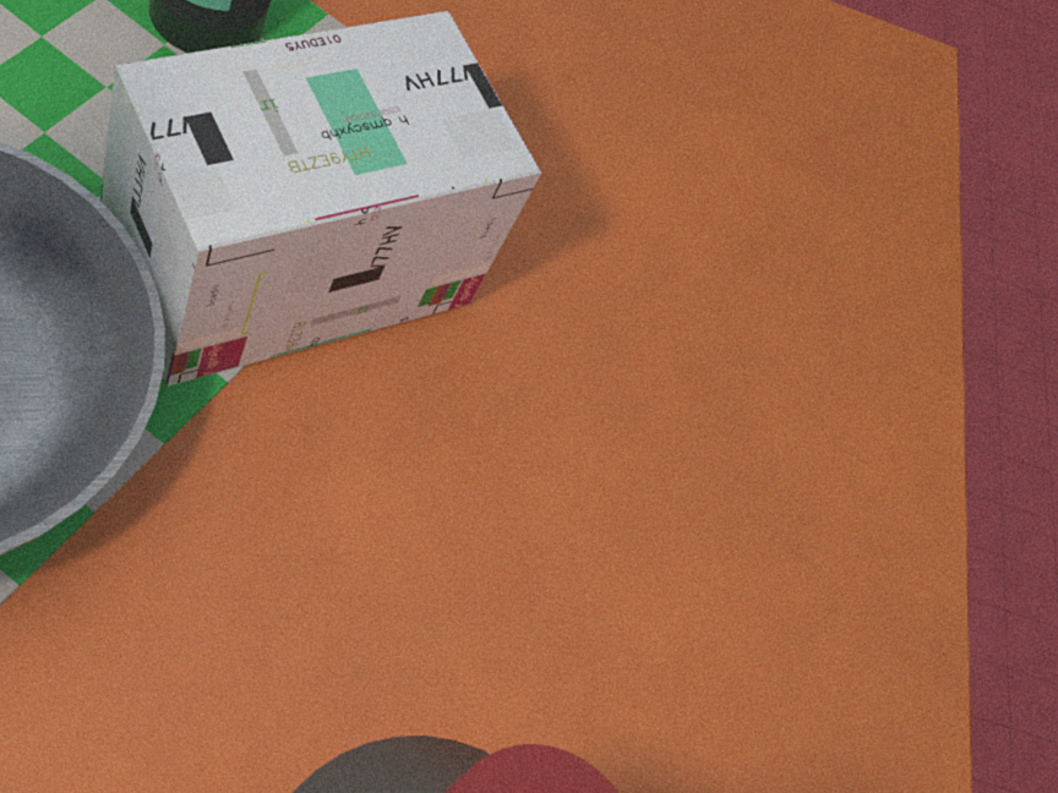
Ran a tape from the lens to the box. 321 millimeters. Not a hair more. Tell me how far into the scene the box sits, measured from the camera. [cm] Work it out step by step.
Depth ~ 32.1 cm (given)
So the depth is 32.1 cm.
